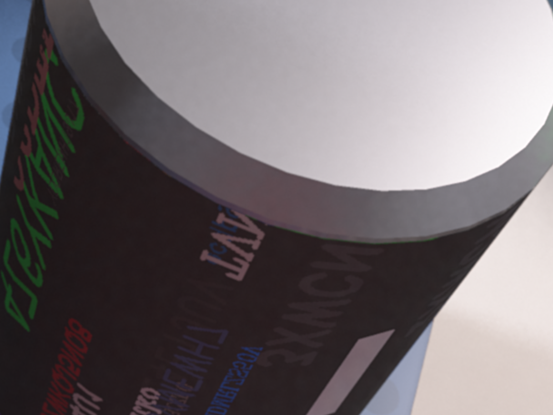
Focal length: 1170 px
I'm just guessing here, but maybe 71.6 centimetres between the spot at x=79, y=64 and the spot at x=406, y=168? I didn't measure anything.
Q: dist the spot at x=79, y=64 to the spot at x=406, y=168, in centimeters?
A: 4 centimetres
